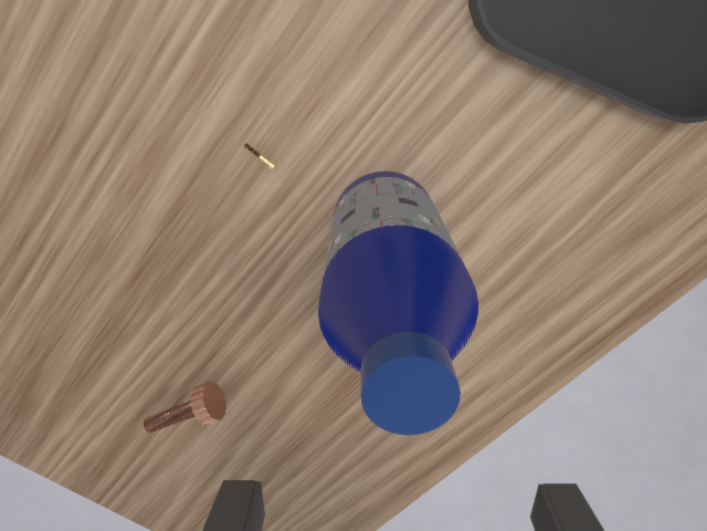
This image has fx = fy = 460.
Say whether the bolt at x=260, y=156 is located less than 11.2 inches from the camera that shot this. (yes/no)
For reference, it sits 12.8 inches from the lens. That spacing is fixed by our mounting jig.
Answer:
No
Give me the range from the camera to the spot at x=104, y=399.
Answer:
16.7 inches
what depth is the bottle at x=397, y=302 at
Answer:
7.4 inches
